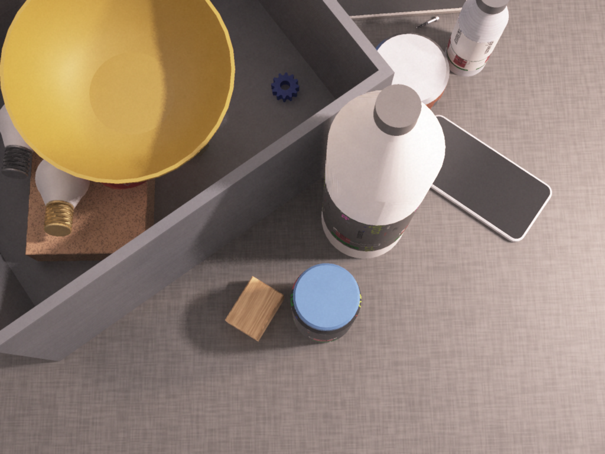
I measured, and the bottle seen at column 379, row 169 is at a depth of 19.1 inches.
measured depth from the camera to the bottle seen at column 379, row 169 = 19.1 inches
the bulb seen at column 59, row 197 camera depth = 25.4 inches
